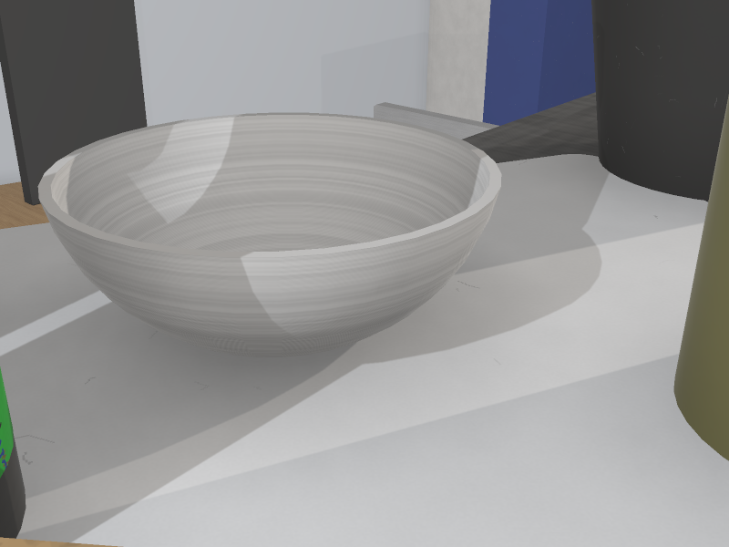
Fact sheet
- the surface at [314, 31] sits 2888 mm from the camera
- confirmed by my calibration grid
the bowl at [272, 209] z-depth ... 222 mm
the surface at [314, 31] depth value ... 2888 mm
